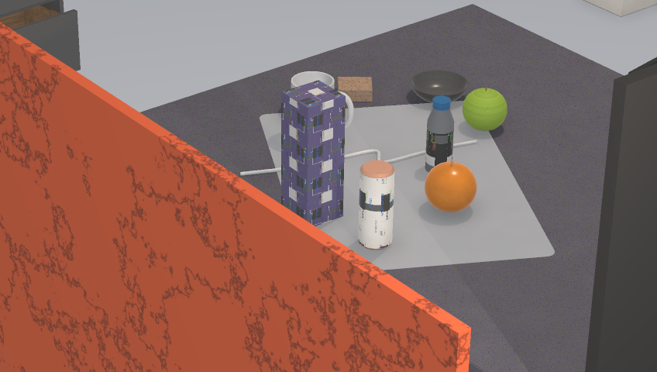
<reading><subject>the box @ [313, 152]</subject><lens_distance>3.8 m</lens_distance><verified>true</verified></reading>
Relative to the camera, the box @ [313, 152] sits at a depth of 3.8 m.
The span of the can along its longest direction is 0.2 m.
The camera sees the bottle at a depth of 4 m.
